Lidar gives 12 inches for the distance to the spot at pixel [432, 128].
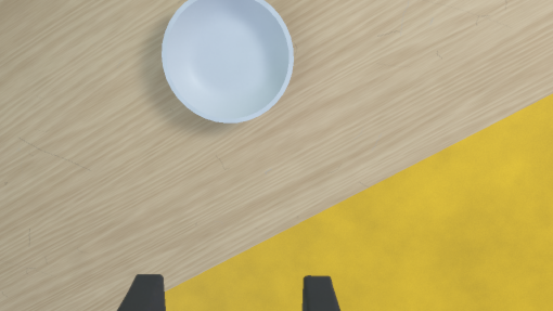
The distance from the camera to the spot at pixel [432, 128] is 12 inches.
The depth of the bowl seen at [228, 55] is 11 inches.
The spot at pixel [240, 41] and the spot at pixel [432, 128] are 5 inches apart.
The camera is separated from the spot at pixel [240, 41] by 11 inches.
